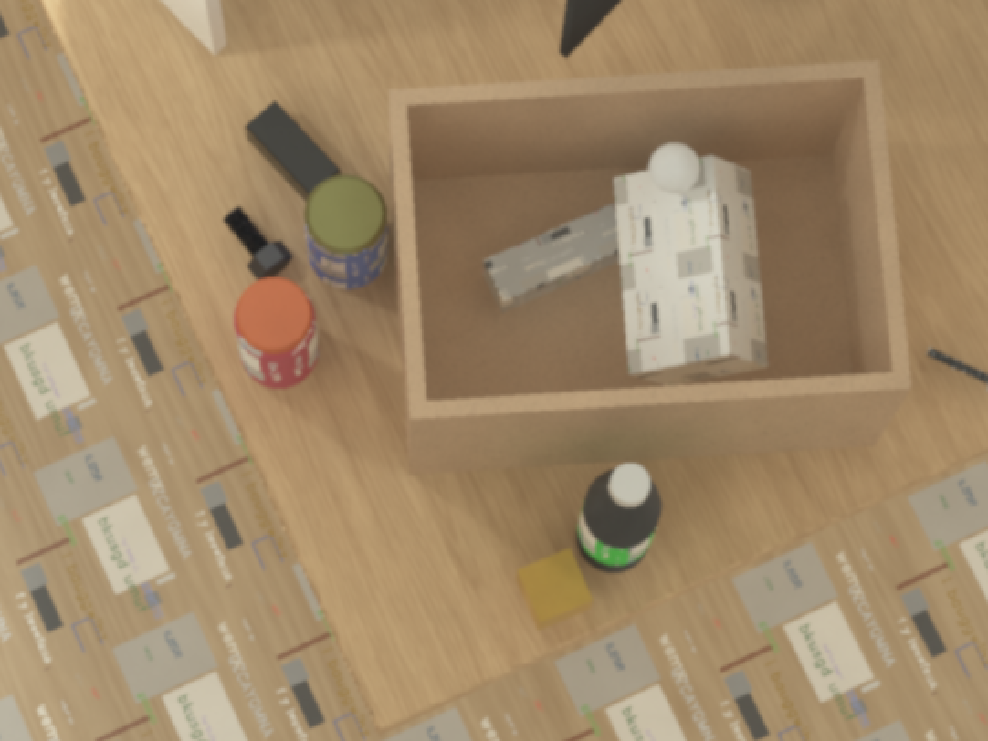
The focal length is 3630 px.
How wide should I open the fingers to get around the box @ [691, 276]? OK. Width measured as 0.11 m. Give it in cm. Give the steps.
True span: about 11.0 cm (from the question)
So the width is 11.0 cm.
